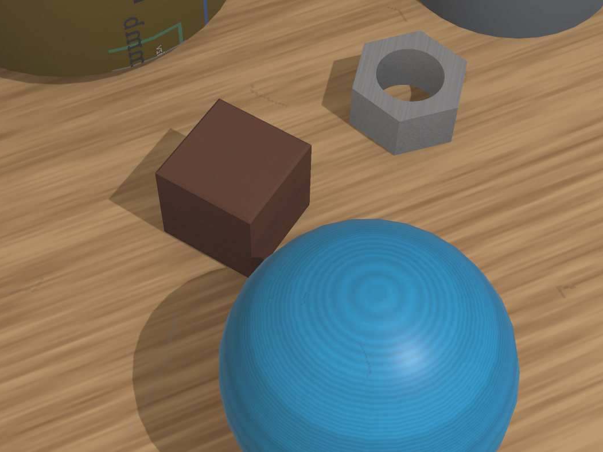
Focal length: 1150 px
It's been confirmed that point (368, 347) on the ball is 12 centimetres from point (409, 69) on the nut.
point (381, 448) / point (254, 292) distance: 4 centimetres
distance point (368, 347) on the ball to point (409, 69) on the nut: 12 centimetres
